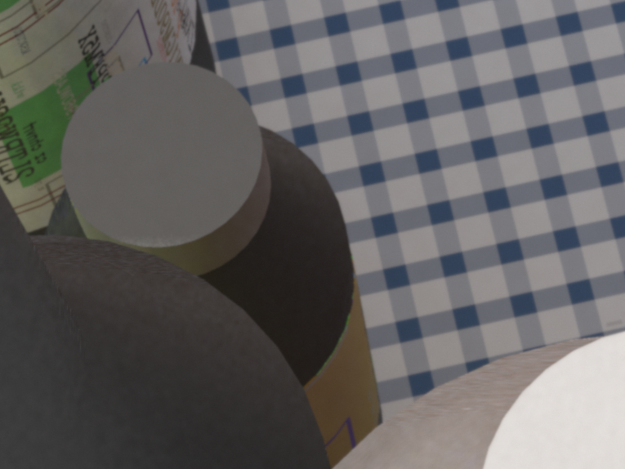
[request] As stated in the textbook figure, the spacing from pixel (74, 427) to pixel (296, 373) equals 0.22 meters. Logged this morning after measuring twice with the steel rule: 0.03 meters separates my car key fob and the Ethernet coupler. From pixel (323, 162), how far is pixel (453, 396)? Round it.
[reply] about 0.37 meters
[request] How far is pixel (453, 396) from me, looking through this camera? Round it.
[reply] about 0.41 meters
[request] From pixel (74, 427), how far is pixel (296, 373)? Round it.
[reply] 0.22 meters
